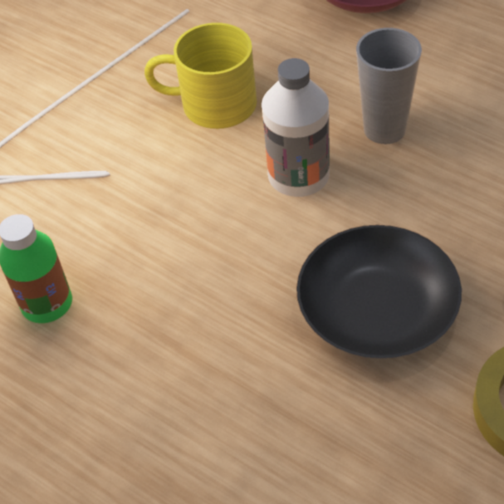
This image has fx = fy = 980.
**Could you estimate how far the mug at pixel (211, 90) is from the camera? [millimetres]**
1038 mm

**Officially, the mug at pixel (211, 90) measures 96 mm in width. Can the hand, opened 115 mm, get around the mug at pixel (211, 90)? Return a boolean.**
true

